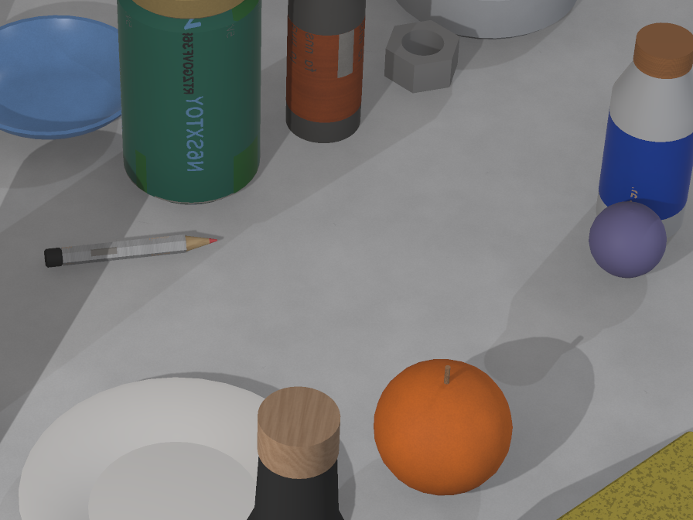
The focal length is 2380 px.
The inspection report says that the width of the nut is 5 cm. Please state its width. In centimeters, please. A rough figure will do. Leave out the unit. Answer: 5
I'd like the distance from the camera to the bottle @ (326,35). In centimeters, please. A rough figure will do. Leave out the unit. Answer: 157
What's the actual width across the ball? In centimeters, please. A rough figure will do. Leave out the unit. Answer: 5
